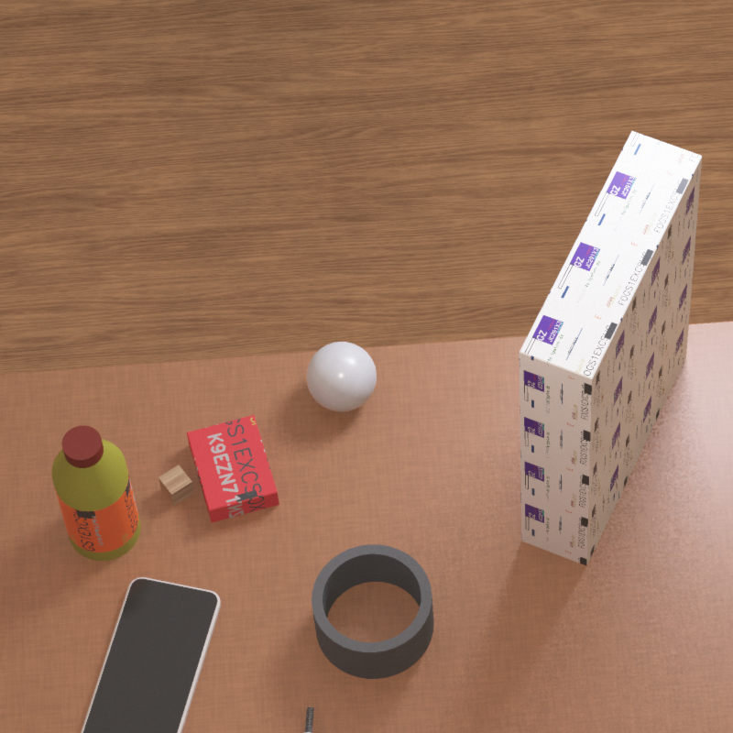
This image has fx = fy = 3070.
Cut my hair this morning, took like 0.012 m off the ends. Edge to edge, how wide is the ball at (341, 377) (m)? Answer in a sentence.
Edge to edge, the ball at (341, 377) spans 0.06 m.
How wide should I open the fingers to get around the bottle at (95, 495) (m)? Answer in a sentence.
The bottle at (95, 495) has a width of 0.06 m.
